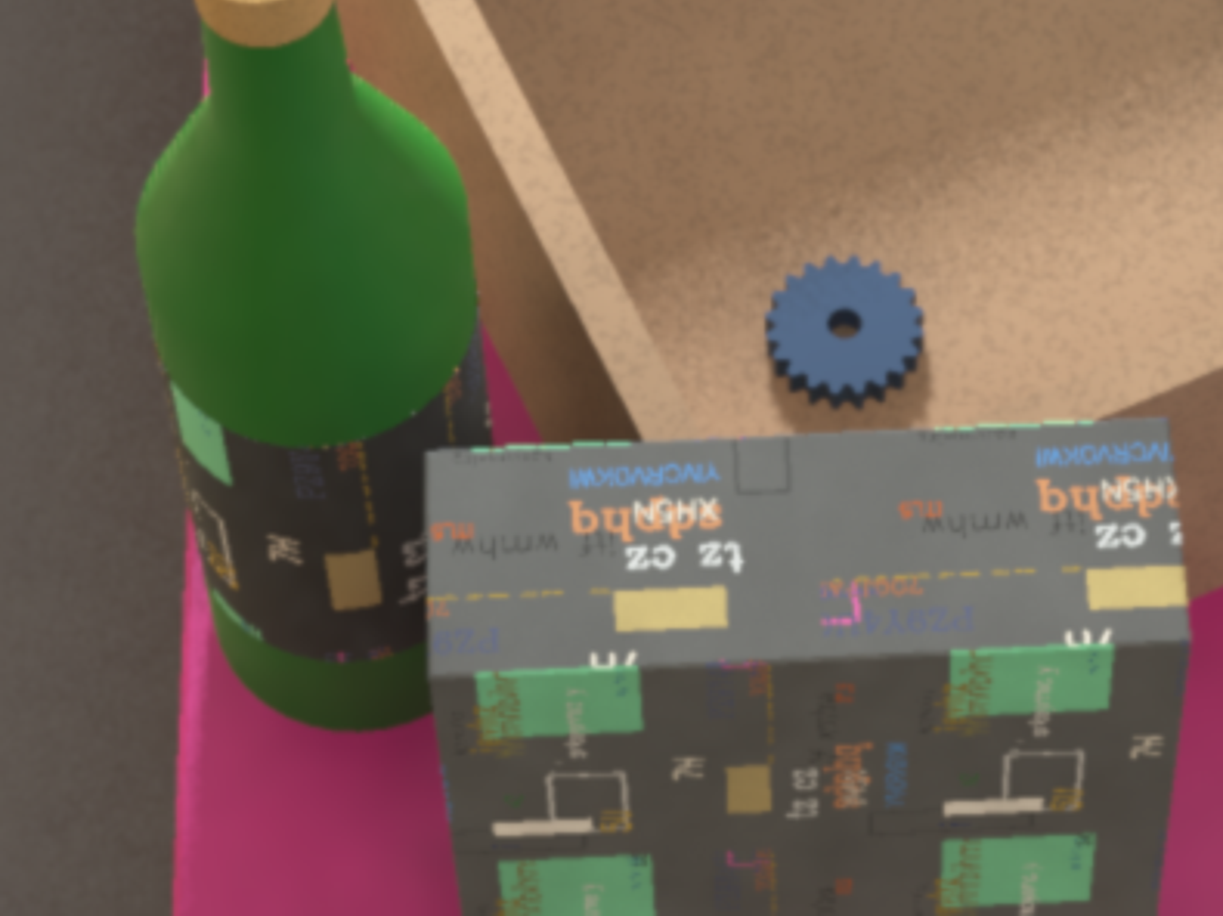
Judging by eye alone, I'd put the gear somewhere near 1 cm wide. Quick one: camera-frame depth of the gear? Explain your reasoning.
True size ≈ 4.1 cm
Opposite edges: (765, 342), (921, 323)
Size in pixels = √((921 - 765)² + (342 - 323)²) = 157 px
Focal length ≈ 5540 px
Depth = focal length · true size / size in pixels = 5540 · 4.1 / 157 = 144.7 cm
